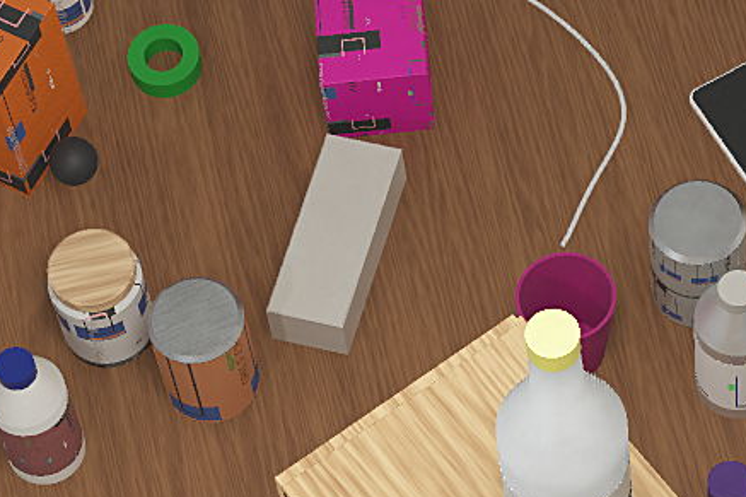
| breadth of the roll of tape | 0.06 m |
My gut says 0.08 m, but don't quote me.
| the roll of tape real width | 0.06 m |
